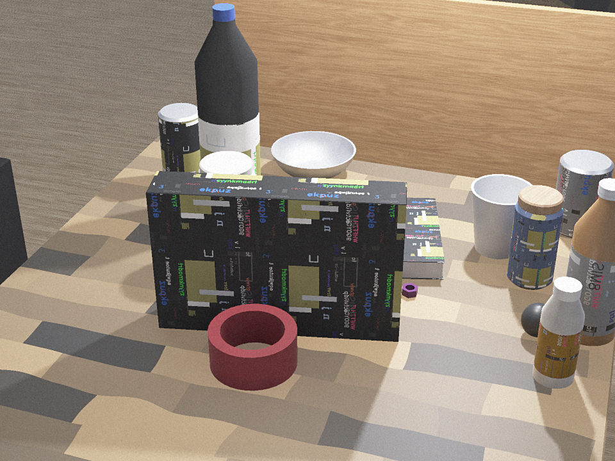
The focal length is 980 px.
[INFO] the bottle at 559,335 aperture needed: 5 cm
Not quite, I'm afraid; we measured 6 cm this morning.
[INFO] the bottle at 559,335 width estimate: 6 cm
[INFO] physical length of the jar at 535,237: 18 cm
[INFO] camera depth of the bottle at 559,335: 141 cm
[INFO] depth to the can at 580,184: 176 cm
